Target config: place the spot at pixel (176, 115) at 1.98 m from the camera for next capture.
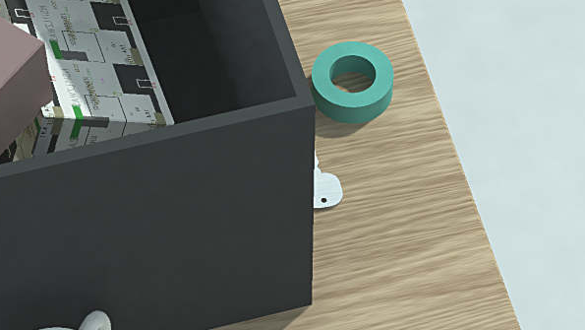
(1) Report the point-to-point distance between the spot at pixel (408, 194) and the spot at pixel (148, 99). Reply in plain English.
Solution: Approximately 0.2 m.
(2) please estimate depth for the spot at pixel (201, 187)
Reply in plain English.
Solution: It's about 1.6 m away.
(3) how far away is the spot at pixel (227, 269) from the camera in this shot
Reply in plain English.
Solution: Roughly 1.68 m from the viewpoint.
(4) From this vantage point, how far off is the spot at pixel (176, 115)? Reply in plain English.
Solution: About 1.83 m.
